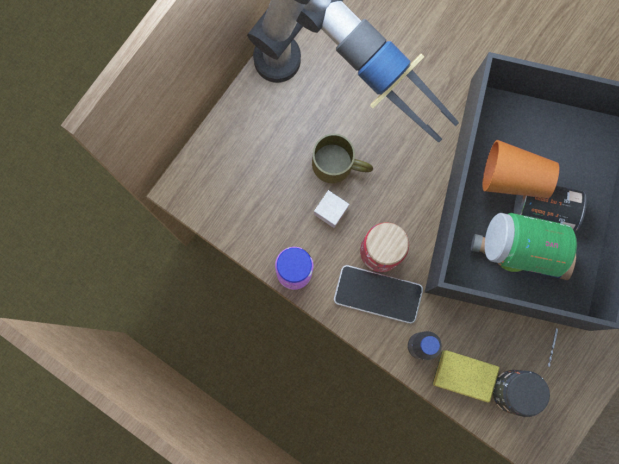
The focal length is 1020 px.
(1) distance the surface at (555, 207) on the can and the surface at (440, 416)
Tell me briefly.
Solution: Around 1.03 meters.
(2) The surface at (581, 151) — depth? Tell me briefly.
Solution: The camera is 1.84 meters from the surface at (581, 151).
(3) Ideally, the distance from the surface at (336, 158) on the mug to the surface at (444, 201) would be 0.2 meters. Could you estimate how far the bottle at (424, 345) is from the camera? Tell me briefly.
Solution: Depth: 1.68 meters.
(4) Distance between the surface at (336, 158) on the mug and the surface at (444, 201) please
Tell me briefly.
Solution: Straight line: 0.21 meters.
